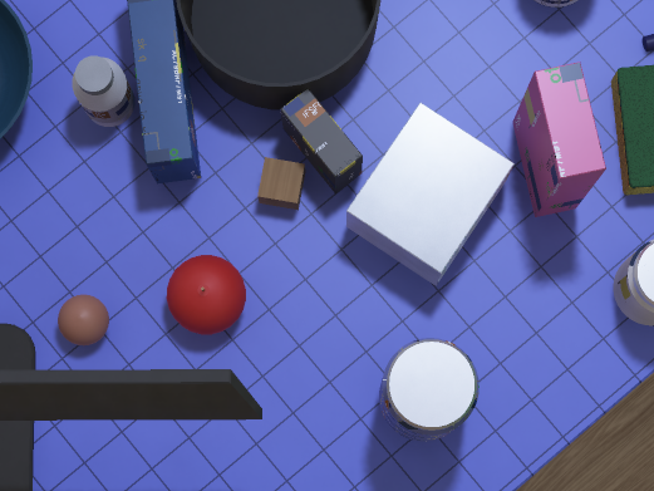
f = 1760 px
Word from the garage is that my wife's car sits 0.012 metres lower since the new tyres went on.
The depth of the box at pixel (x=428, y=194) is 1.43 metres.
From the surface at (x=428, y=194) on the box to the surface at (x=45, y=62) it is 0.36 metres.
